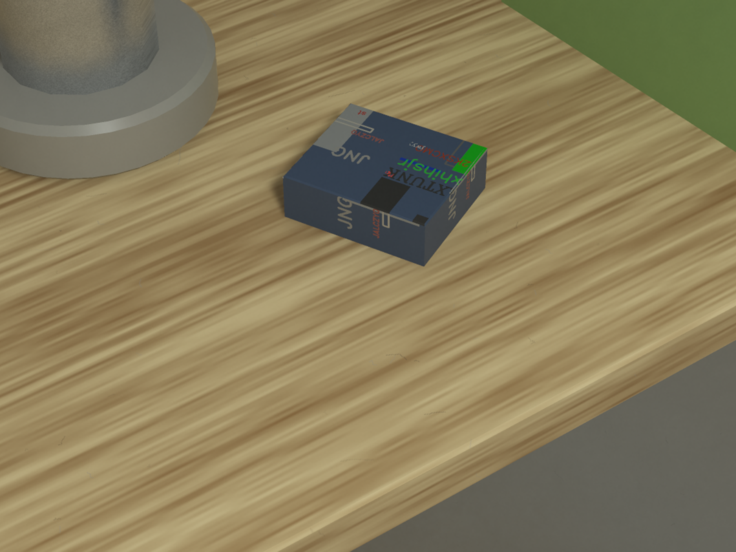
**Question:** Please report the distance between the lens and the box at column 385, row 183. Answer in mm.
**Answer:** Around 825 millimeters.

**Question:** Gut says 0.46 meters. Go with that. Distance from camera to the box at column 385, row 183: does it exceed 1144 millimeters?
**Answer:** no

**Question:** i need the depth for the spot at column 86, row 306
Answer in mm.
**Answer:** Close to 801 millimeters.

